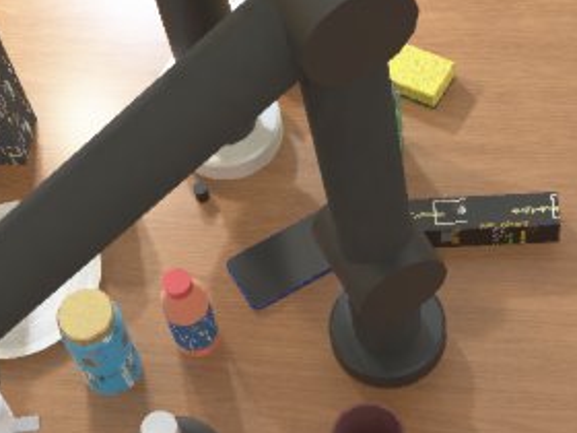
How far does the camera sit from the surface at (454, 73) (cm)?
166.9
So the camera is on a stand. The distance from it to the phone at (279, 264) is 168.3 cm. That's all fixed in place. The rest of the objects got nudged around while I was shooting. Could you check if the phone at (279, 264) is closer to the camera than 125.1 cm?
nope
